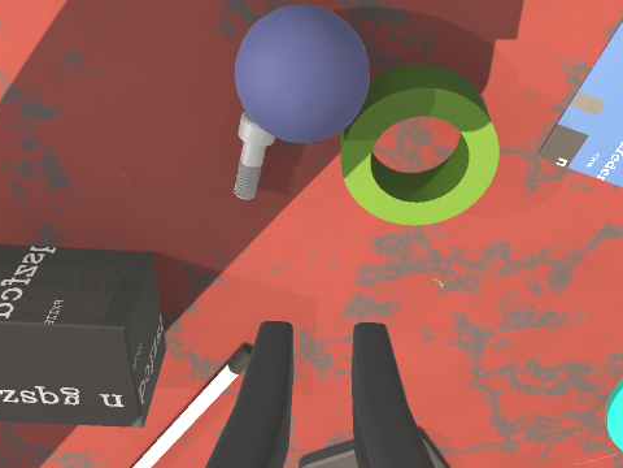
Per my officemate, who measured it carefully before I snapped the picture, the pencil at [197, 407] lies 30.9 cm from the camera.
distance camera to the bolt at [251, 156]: 22.5 cm.
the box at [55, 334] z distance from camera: 23.2 cm.
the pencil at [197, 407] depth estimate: 30.9 cm.
